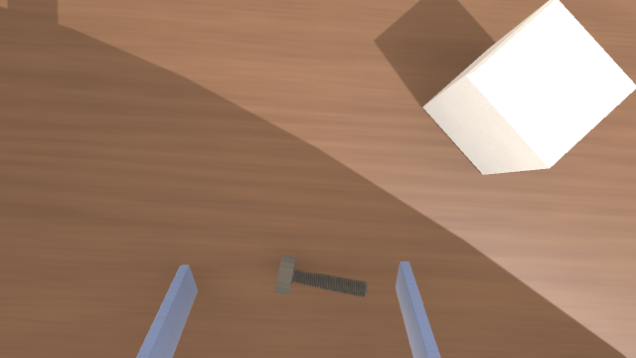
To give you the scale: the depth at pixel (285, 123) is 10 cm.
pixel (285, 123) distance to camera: 10 cm.
